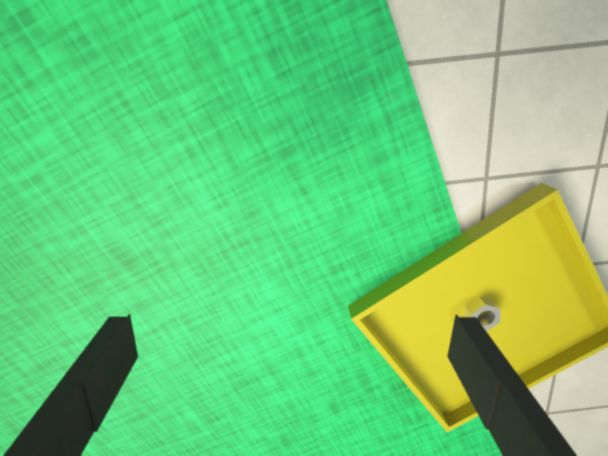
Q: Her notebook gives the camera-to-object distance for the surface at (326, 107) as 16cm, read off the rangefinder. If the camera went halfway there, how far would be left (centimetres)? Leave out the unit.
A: 8
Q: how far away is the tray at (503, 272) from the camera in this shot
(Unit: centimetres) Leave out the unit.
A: 19.2
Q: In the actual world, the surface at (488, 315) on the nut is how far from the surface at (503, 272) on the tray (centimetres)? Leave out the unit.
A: 2.5
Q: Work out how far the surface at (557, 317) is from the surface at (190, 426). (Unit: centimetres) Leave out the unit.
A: 21.5
